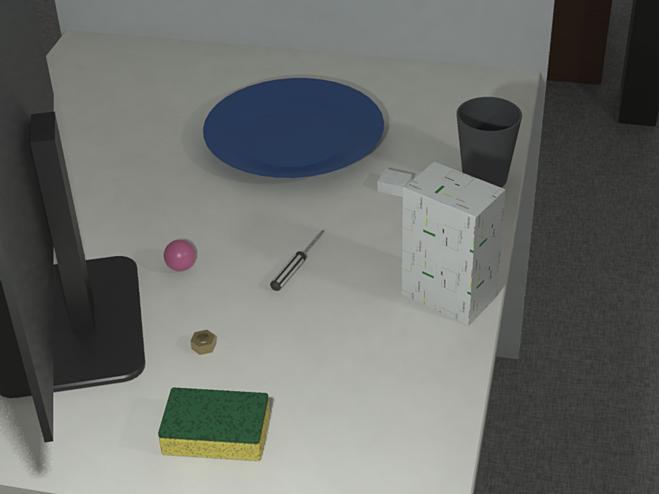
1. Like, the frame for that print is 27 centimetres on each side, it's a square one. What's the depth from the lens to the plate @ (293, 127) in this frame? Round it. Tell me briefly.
172 centimetres from the camera.
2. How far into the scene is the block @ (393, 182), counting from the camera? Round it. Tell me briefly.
The depth is 159 centimetres.
